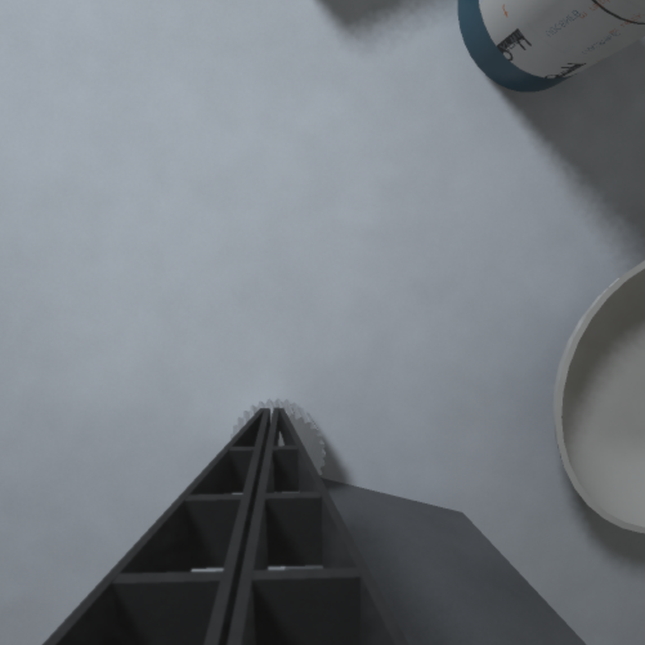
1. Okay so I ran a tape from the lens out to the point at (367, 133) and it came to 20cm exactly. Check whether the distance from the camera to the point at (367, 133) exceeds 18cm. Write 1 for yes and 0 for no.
1
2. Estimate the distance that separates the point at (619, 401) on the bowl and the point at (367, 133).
20cm
